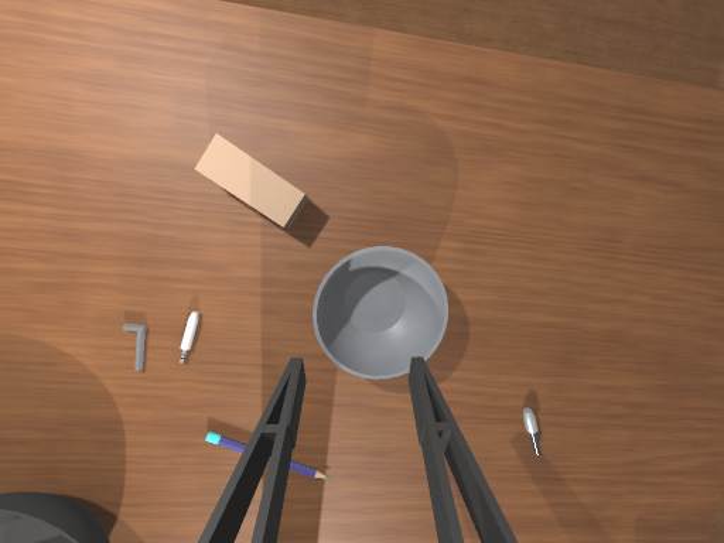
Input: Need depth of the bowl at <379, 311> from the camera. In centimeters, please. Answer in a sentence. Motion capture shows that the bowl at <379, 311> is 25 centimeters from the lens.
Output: The bowl at <379, 311> has a depth from the camera of 25 centimeters.
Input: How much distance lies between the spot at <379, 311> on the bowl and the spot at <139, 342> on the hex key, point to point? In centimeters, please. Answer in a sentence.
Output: Measured point to point, the spot at <379, 311> on the bowl and the spot at <139, 342> on the hex key are 20 centimeters apart.
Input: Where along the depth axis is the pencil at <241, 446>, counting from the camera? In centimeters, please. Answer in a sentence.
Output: Seen from the camera, the pencil at <241, 446> lies at a depth of 25.4 centimeters.
